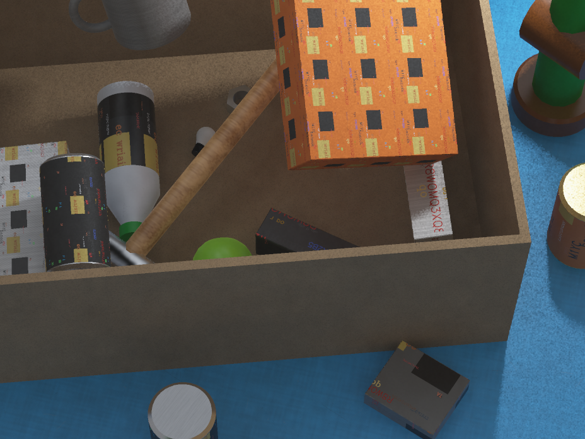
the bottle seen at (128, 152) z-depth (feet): 6.6
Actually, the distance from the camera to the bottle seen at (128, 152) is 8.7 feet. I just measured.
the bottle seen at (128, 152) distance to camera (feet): 8.7
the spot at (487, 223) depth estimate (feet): 8.6
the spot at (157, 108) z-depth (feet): 9.1
